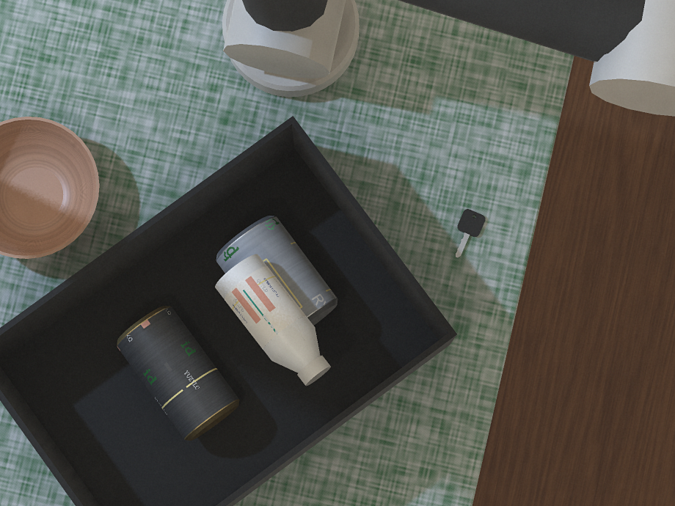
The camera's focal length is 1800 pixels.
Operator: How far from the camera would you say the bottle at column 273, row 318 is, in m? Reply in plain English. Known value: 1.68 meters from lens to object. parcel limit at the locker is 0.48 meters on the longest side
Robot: 1.68 meters, as you mentioned.
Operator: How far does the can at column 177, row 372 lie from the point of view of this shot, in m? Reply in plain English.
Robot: It's 1.73 meters away.
